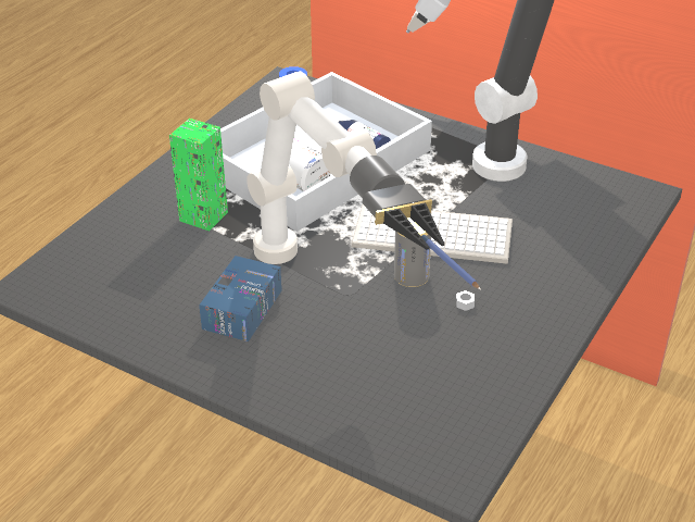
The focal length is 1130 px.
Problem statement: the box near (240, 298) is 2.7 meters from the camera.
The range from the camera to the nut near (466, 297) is 2.8 meters.
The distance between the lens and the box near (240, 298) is 2.7 meters.
